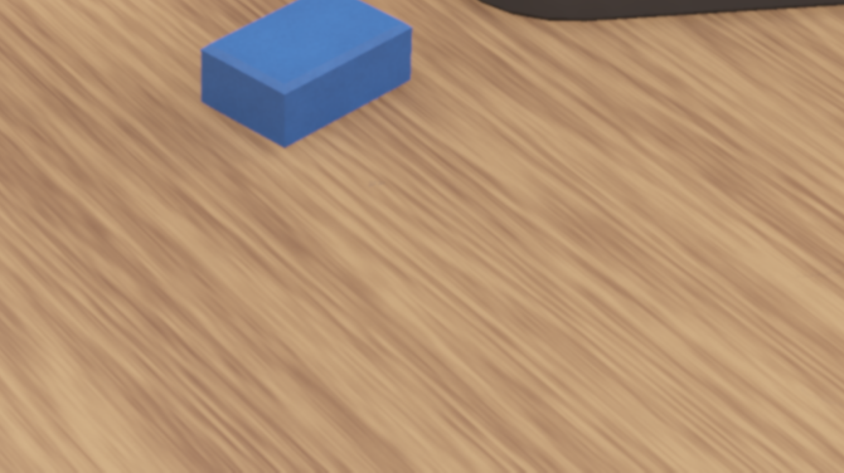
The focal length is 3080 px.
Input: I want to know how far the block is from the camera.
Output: 568 millimeters
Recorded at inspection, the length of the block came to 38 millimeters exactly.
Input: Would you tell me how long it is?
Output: 38 millimeters
